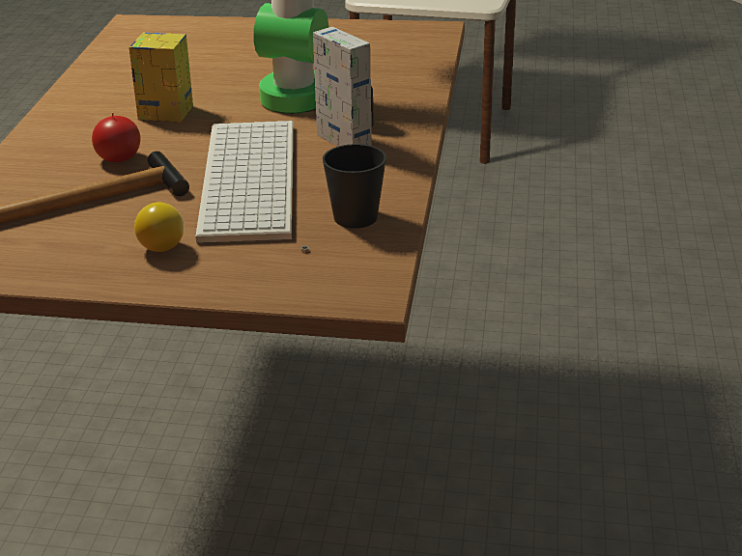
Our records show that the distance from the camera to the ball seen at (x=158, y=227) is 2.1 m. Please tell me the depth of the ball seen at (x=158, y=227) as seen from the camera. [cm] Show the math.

Distance from the camera = 210.0 cm (as stated)
There's nothing to calculate: the depth is 210.0 cm.
